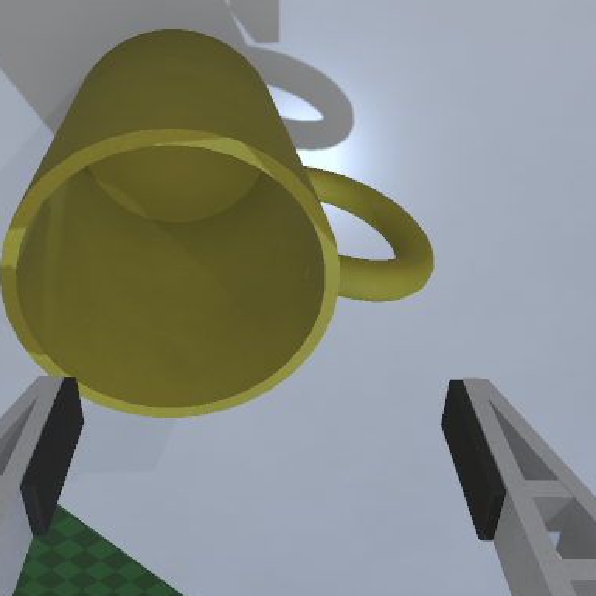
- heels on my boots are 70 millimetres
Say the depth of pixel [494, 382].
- Roughly 294 millimetres.
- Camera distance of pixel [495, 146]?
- Roughly 231 millimetres.
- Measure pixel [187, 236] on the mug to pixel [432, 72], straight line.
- Roughly 98 millimetres.
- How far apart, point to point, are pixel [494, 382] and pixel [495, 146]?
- Roughly 111 millimetres.
